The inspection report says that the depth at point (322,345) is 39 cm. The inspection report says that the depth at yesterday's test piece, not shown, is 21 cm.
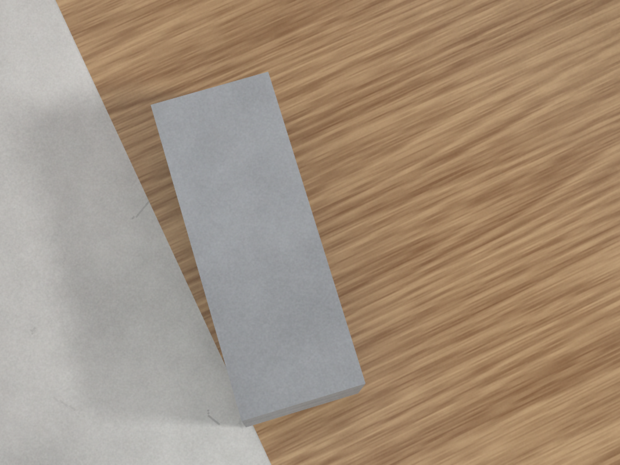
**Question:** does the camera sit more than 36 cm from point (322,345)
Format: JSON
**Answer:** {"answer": true}

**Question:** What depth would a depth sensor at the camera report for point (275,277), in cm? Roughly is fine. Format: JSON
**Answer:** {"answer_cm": 39}

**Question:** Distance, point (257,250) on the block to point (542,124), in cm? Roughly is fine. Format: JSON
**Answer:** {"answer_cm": 13}

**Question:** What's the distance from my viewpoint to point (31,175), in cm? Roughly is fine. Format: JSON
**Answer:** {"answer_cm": 44}

